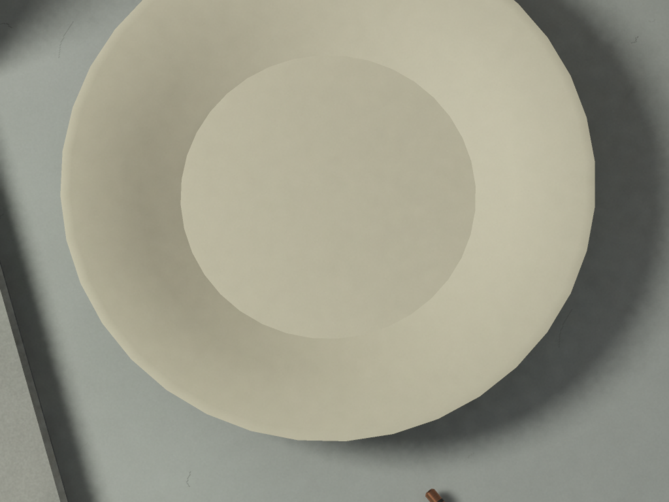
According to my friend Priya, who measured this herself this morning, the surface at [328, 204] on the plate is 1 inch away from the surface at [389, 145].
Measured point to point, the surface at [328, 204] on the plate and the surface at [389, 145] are 1 inch apart.
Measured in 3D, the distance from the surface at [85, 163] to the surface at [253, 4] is 3 inches.
